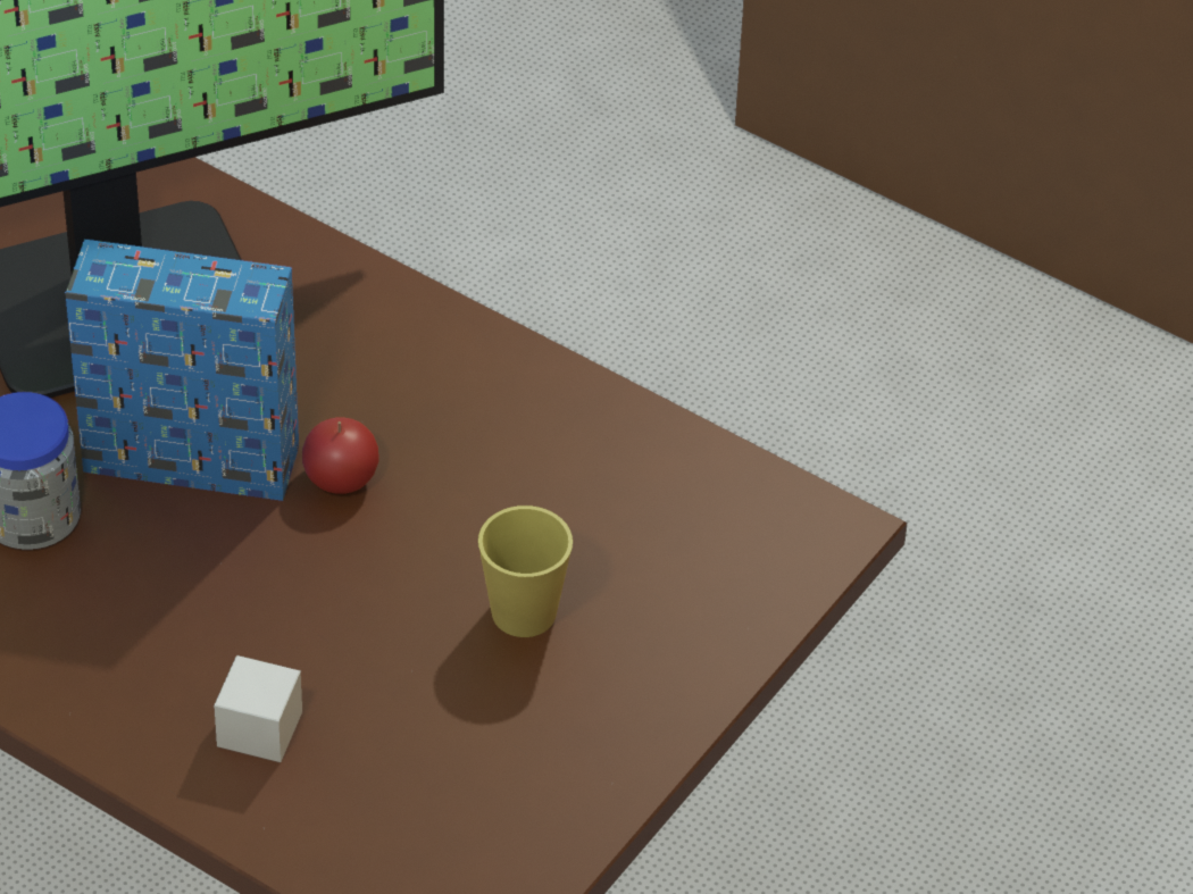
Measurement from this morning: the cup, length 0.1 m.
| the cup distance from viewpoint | 3.25 m |
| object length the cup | 0.1 m |
